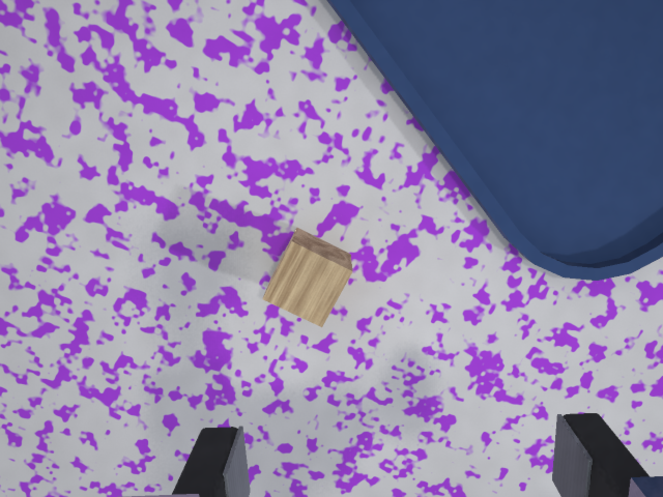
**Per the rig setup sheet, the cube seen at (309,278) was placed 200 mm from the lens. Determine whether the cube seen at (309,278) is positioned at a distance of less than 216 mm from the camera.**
Yes.

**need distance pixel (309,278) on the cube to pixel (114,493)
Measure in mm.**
About 160 mm.

